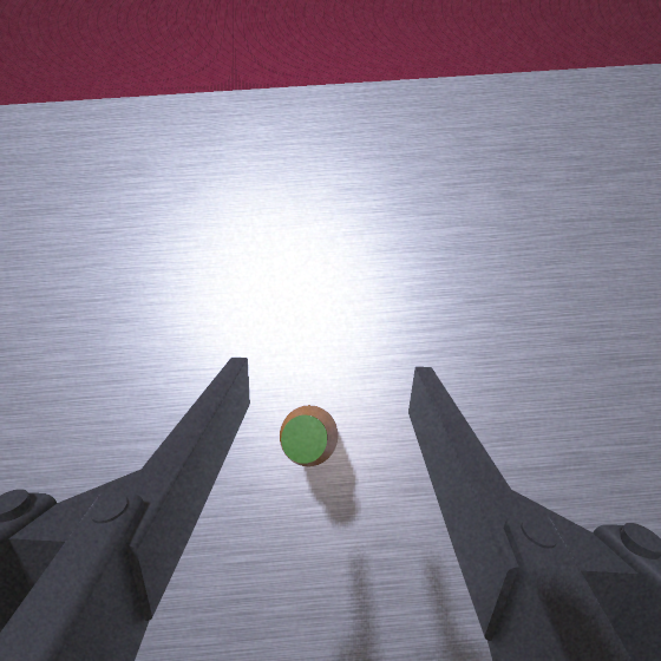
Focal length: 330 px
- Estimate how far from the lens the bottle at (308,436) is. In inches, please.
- ~8.4 inches.
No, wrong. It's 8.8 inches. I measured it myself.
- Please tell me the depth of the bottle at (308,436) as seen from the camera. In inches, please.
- 8.8 inches.
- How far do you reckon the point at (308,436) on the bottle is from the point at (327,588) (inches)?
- ~8.5 inches.
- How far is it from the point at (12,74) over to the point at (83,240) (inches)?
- ~85.9 inches.
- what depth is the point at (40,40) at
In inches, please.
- ~69 inches.
